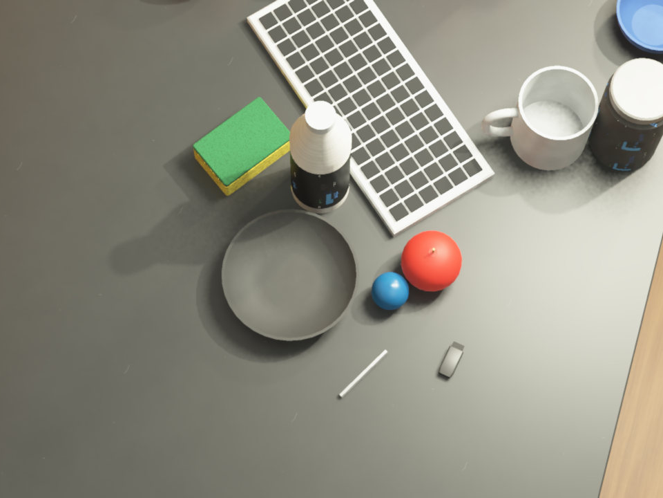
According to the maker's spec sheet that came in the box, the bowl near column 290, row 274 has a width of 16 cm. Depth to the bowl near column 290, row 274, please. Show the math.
Actual size = 16.0 cm (your figure)
Endpoints: (243, 227), (337, 321)
Apparent size = sqrt((337 - 243)^2 + (321 - 227)^2) = 133 px
Focal length: about 1810 px
Distance = focal length * actual size / apparent size = 1810 * 16.0 / 133 = 217.7 cm
